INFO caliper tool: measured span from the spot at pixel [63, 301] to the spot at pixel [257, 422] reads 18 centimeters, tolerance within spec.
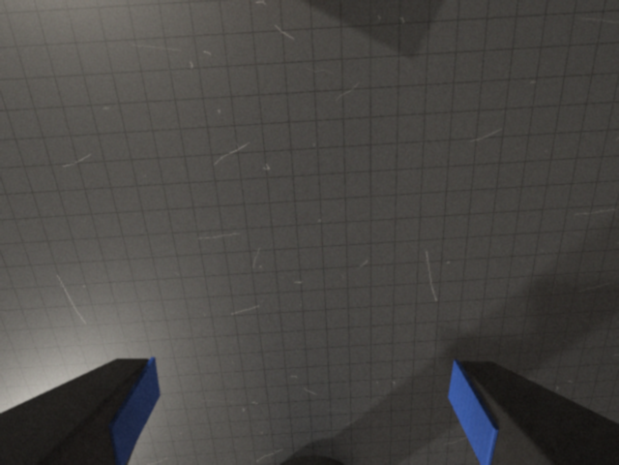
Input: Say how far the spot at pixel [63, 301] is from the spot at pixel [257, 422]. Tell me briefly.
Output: It comes to 18 centimeters.
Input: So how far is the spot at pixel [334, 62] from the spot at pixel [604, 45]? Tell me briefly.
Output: I get 16.2 centimeters.
